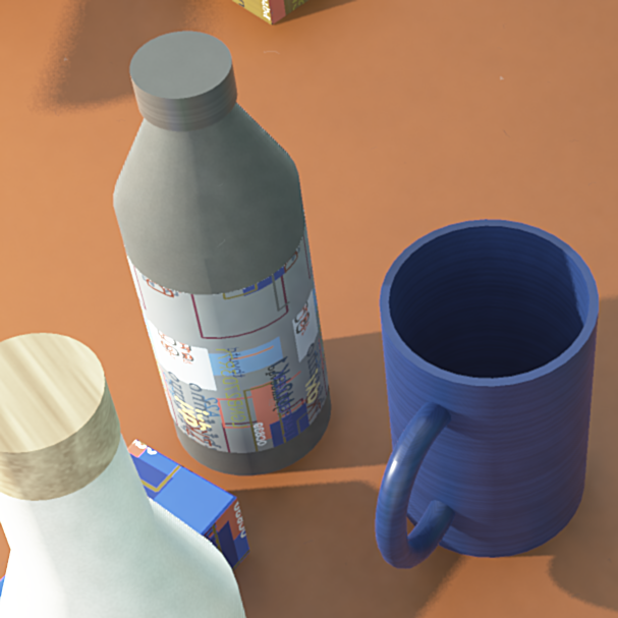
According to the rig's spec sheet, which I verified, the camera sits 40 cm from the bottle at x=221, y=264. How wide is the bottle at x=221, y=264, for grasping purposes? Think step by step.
Depth ~ 40.0 cm (your figure)
Edges: (132, 276), (306, 229)
Apparent size = sqrt((306 - 132)**2 + (276 - 229)**2) = 180 px
Focal length ~ 1550 px
Actual size = depth * apparent size / focal length = 40.0 * 180 / 1550 = 4.6 cm
